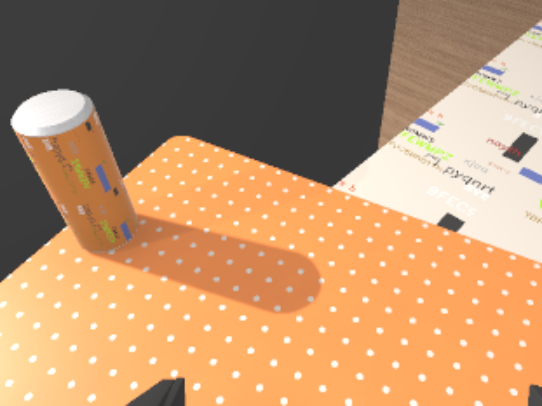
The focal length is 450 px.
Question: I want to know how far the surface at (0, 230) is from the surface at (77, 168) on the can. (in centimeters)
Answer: 35.7 cm

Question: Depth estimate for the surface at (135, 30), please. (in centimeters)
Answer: 59.4 cm

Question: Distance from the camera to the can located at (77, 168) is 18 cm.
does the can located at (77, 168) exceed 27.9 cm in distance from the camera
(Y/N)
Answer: N

